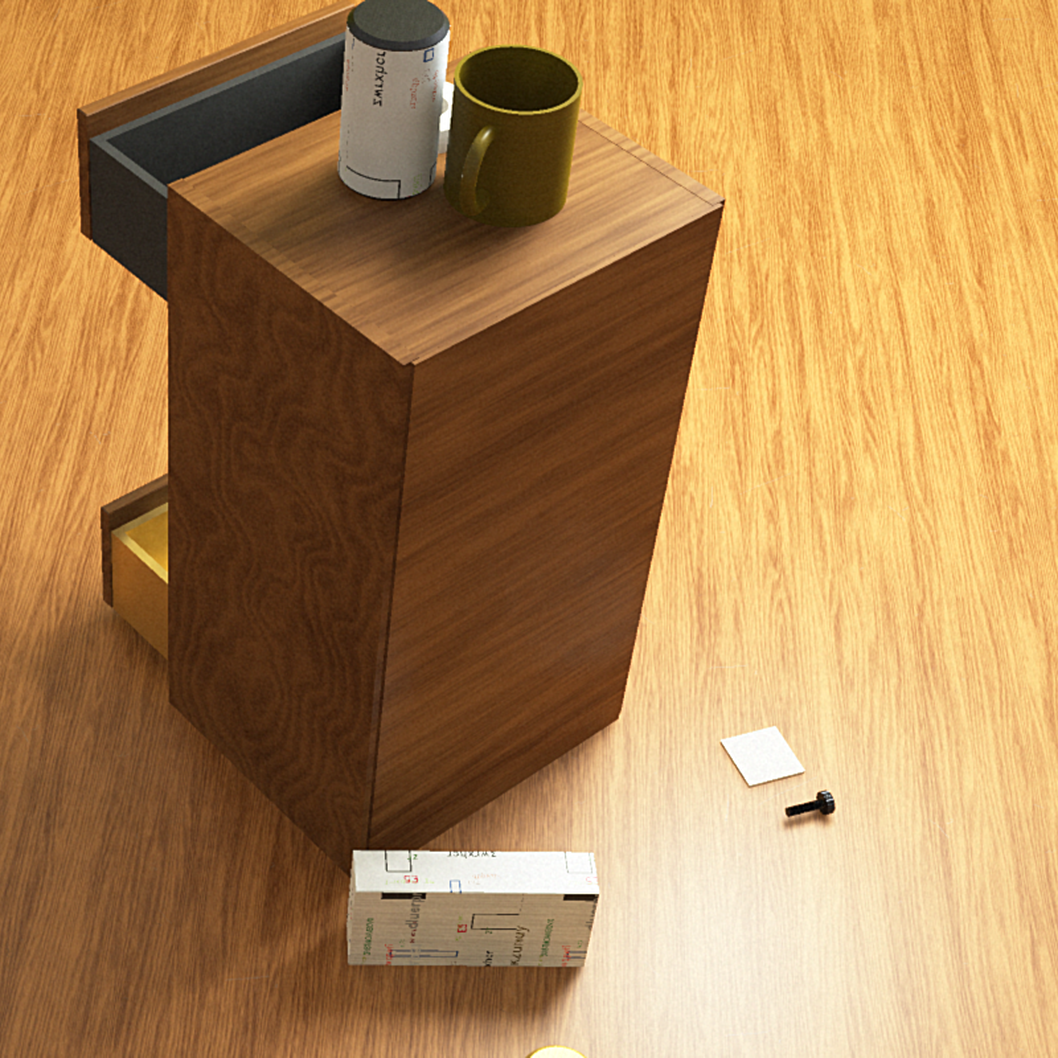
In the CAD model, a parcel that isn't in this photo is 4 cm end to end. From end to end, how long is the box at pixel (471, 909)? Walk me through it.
Distance from the camera ≈ 164.3 cm
Opposite edges: (348, 907), (595, 909)
Span in pixels = sqrt((595 - 348)^2 + (909 - 907)^2) = 247 px
Focal length ≈ 2270 px
True span = distance from the camera * span in pixels / focal length = 164.3 * 247 / 2270 = 17.9 cm
